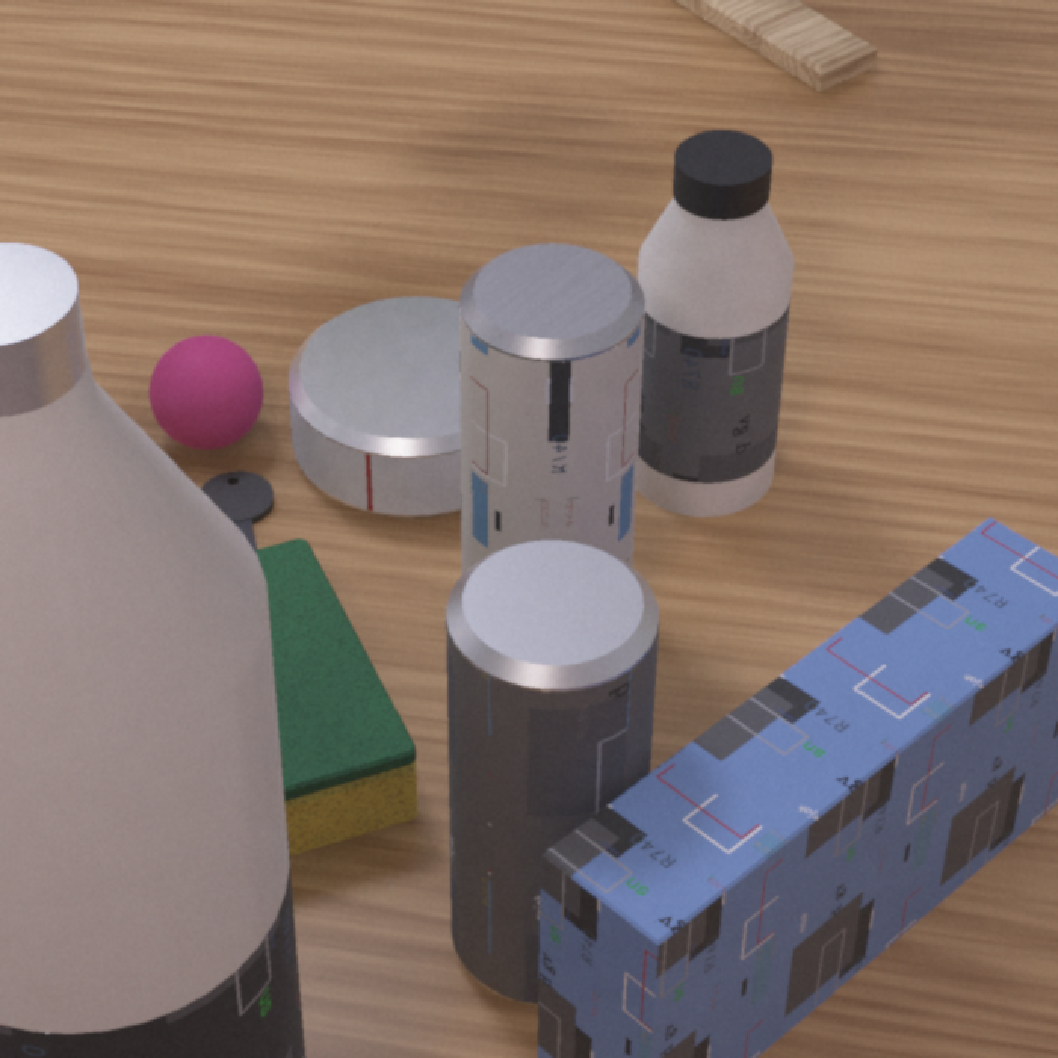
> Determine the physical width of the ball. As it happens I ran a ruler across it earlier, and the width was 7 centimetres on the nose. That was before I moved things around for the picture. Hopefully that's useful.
7 centimetres
